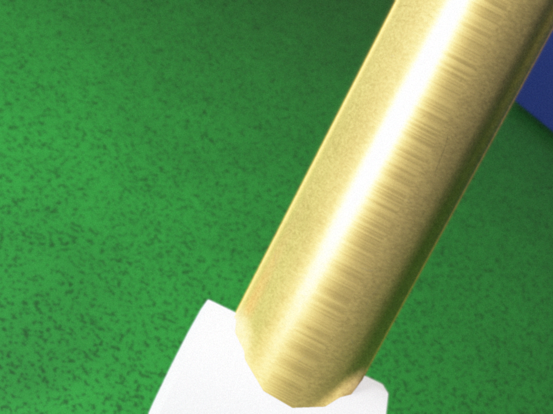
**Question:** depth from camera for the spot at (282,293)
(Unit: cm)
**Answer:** Its depth is about 34 cm.

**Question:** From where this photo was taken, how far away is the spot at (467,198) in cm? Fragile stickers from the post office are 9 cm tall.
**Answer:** It's about 108.8 cm away.

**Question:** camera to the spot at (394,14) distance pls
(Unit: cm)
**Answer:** I'd say 33.6 cm.

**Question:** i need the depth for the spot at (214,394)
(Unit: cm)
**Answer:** I'd estimate 33.7 cm.

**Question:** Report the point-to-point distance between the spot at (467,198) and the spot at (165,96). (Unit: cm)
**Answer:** Approximately 30.9 cm.

